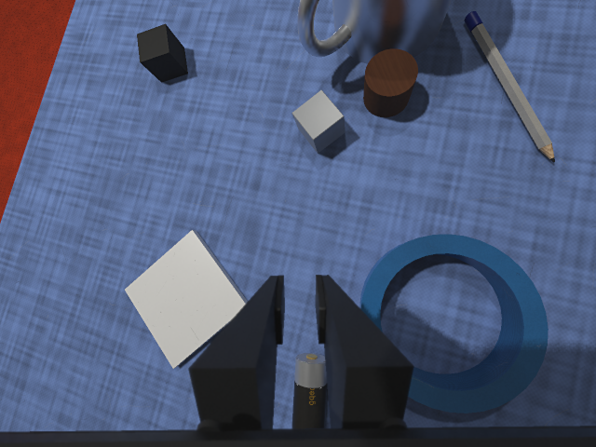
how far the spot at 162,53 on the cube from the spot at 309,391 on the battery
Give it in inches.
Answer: Approximately 10.5 inches
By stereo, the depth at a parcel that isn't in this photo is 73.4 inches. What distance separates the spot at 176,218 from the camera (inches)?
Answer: Approximately 9.1 inches
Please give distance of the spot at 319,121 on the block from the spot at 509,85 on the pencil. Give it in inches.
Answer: Approximately 5 inches
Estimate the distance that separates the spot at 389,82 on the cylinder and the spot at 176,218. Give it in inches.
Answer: Approximately 7.3 inches
